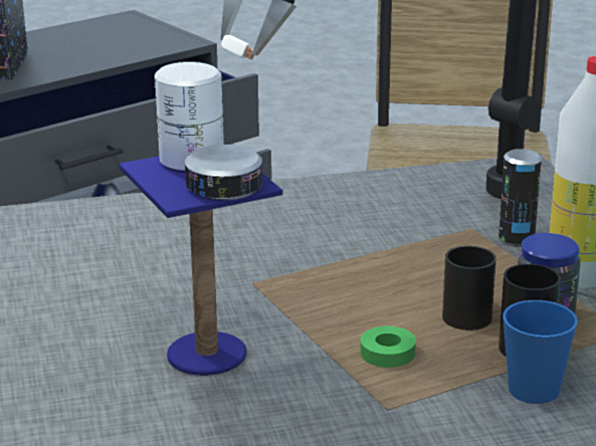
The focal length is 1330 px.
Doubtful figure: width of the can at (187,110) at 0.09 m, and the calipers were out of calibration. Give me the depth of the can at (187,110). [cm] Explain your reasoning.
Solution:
Actual size ≈ 7.3 cm
Endpoints: (157, 118), (222, 115)
Size in the image = √((222 - 157)² + (118 - 115)²) = 65 px
Depth = focal length × actual size / size in the image = 1330 × 7.3 / 65 = 149.4 cm
